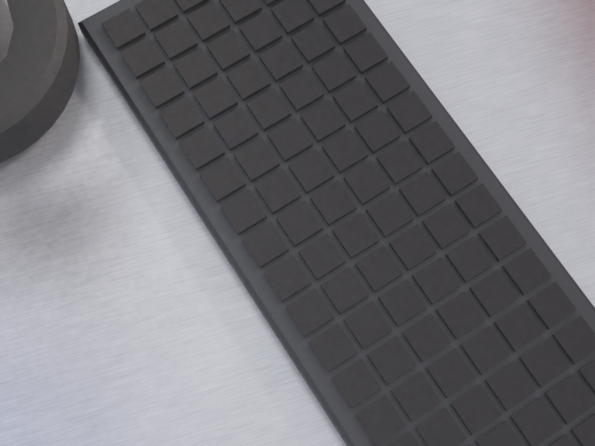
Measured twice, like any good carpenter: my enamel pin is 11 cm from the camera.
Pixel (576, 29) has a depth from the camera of 47 cm.
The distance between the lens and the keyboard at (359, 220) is 42 cm.
